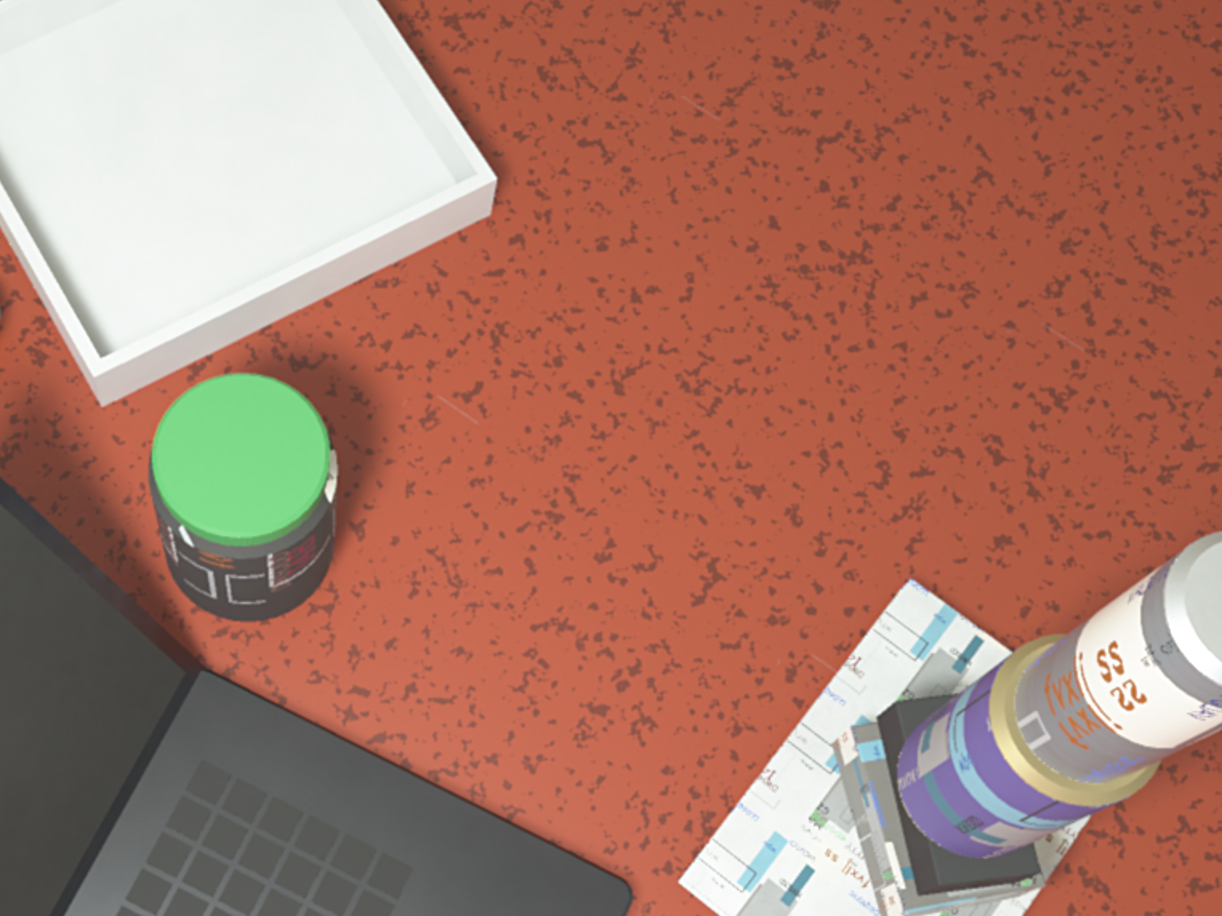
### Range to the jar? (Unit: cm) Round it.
Approx. 78 cm.

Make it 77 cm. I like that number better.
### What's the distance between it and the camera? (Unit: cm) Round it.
Approx. 78 cm.

